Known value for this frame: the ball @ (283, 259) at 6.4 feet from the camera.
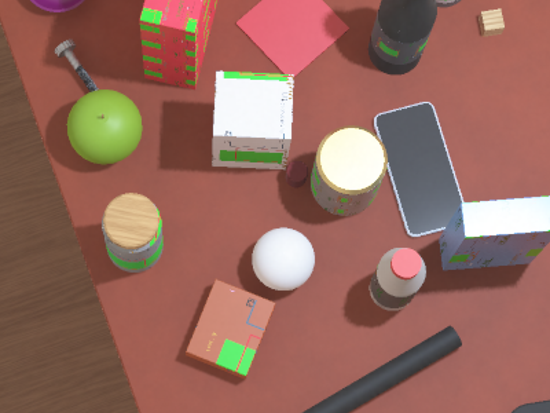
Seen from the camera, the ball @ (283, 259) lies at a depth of 6.4 feet.
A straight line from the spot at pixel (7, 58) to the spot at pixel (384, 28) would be 2.9 feet long.
